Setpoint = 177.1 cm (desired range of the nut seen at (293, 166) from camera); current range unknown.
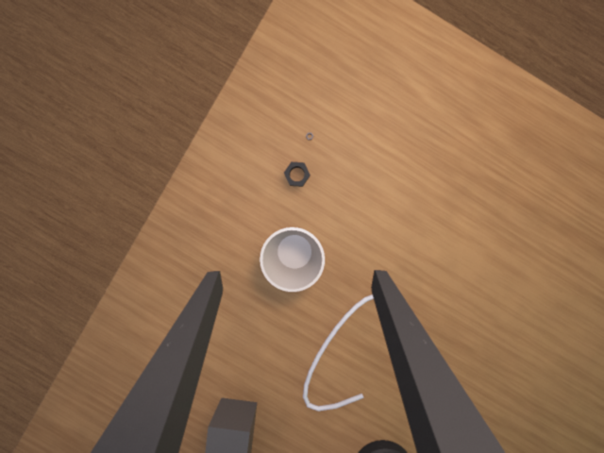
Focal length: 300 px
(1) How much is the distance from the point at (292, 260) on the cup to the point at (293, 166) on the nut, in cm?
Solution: 13.2 centimetres
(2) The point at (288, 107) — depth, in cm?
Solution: It's roughly 42.6 centimetres from the lens.
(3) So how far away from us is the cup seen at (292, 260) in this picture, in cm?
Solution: Estimated at 43.3 centimetres.
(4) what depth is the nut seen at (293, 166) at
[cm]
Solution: 41.3 centimetres from the camera.
